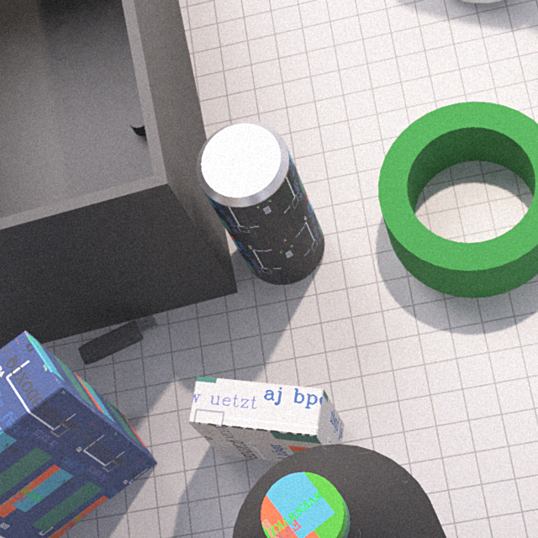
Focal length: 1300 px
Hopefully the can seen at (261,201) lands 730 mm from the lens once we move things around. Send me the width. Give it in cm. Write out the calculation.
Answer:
Depth ~ 74.4 cm
Edge pixels: (223, 223), (302, 183)
Apparent span = sqrt((302 - 223)**2 + (223 - 183)**2) = 89 px
True span = depth * apparent span / focal length = 74.4 * 89 / 1300 = 5.1 cm
